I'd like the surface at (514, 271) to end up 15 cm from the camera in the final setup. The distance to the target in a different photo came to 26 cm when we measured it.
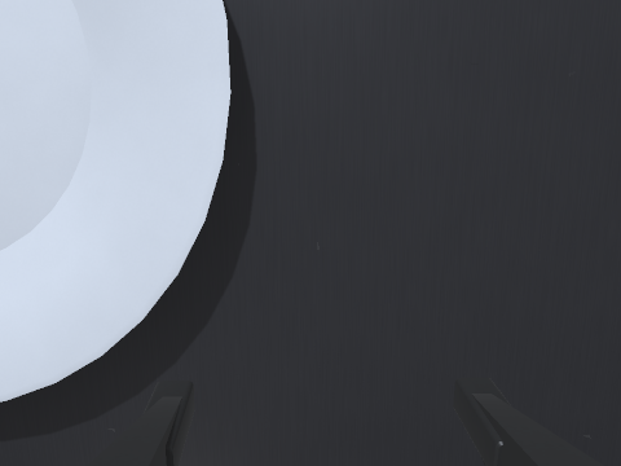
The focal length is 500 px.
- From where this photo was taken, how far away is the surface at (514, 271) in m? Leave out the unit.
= 0.197
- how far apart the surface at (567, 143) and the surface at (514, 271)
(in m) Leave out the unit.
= 0.051
